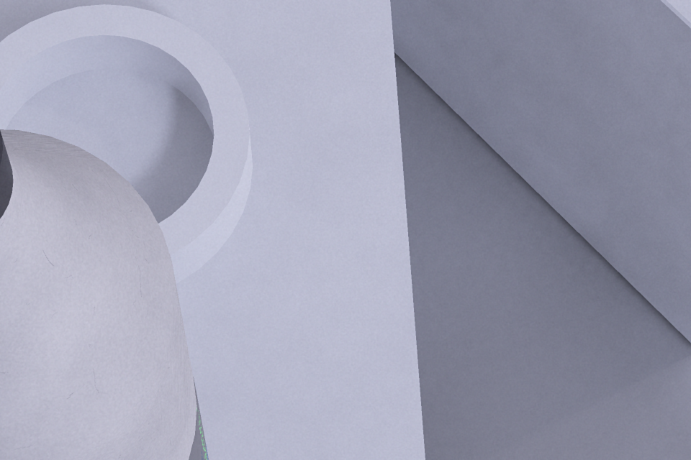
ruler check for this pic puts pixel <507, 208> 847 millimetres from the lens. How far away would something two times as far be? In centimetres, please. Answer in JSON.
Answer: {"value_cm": 169.4}
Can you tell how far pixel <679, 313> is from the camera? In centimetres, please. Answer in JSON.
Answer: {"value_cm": 81.4}
